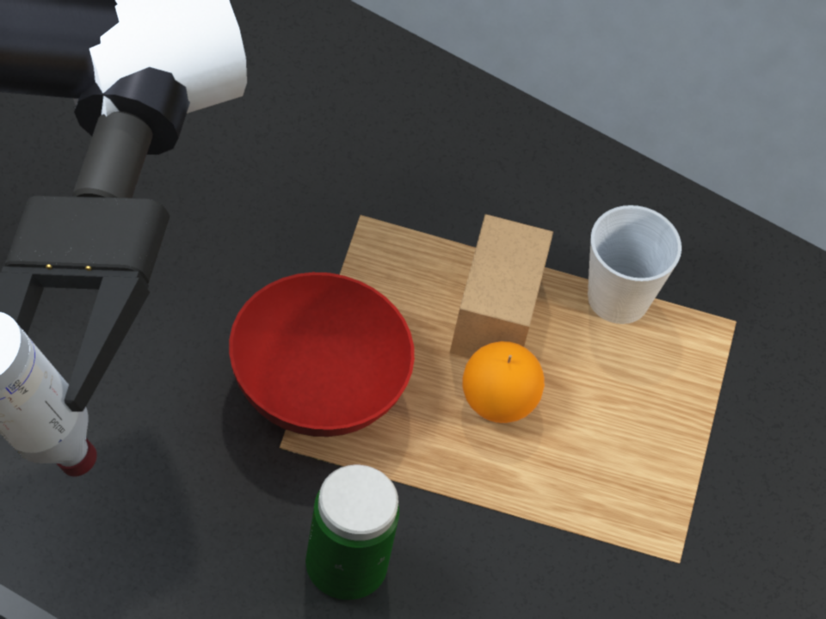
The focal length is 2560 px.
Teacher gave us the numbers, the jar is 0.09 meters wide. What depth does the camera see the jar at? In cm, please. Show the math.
Real span ≈ 9.0 cm, as given
Edge pixels: (311, 525), (393, 539)
Span in pixels = √((393 − 311)² + (539 − 525)²) = 83 px
Depth = focal length × real span ÷ span in pixels = 2560 × 9.0 ÷ 83 = 277.6 cm
